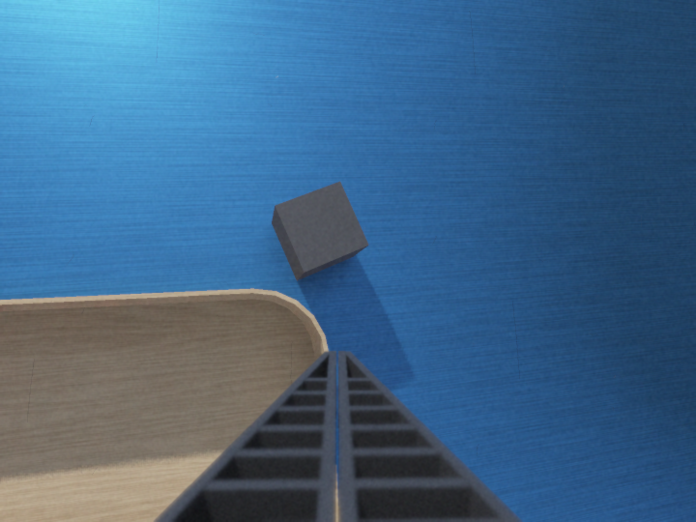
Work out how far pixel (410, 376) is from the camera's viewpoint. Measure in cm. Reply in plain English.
The depth is 29.9 cm.
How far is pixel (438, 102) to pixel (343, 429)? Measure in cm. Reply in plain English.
Looks like 30.6 cm.
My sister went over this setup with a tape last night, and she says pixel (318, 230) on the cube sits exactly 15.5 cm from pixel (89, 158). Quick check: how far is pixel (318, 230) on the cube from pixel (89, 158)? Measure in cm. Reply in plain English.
The stated value is 15.5 cm.
